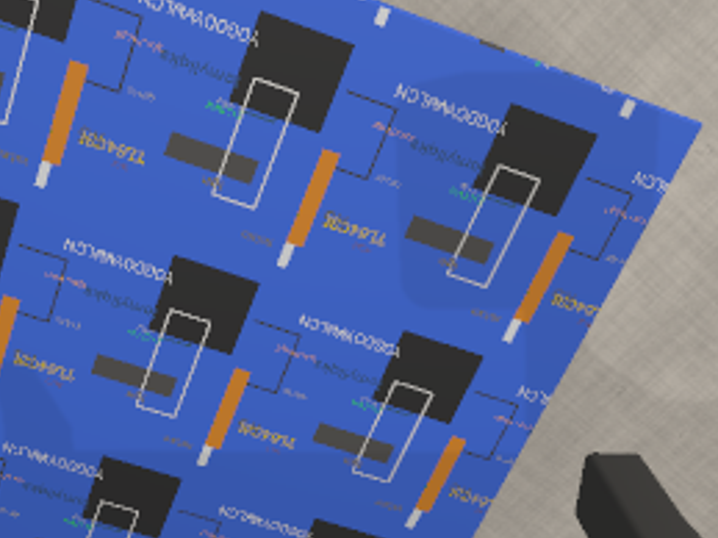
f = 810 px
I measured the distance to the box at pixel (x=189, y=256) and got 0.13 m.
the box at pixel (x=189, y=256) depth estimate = 0.13 m
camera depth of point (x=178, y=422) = 0.14 m
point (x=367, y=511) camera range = 0.15 m
